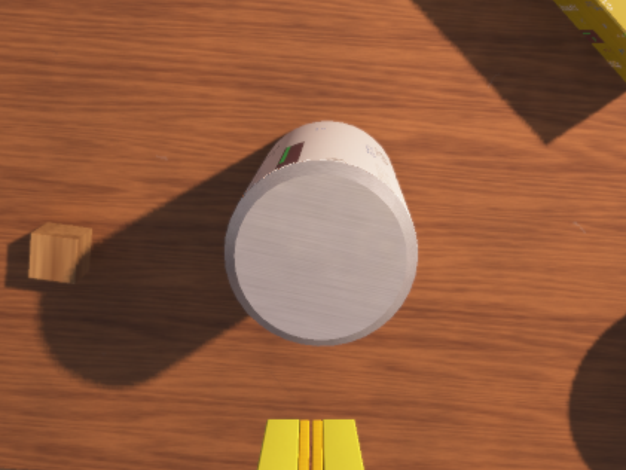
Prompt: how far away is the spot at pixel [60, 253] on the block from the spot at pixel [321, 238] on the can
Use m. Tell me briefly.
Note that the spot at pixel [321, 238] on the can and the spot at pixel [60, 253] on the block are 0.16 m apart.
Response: I get 0.16 m.

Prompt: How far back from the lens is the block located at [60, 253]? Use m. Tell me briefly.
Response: The depth is 0.36 m.

